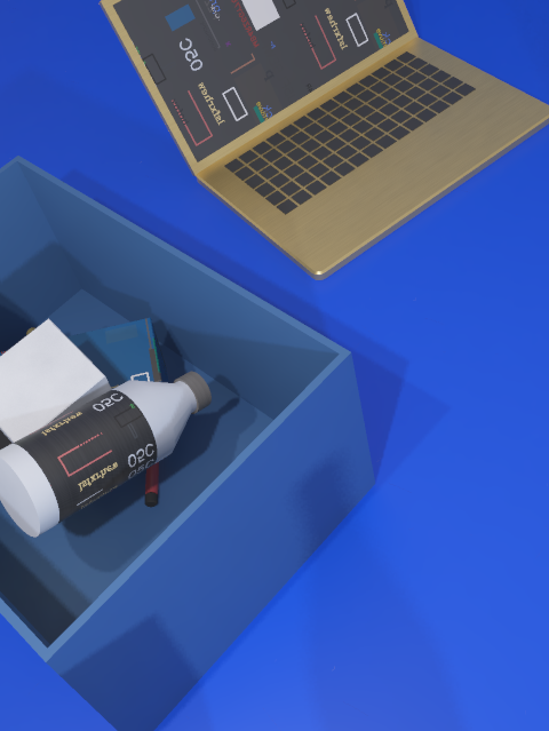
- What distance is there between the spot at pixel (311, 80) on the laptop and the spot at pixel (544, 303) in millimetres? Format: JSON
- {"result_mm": 391}
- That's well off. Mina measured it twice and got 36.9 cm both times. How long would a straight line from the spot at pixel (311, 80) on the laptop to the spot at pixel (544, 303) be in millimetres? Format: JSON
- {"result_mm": 369}
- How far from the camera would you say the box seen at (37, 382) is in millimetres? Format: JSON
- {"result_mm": 617}
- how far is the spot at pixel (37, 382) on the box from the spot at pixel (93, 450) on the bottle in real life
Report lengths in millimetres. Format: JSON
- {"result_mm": 75}
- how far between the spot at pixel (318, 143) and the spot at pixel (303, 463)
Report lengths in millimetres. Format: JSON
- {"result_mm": 441}
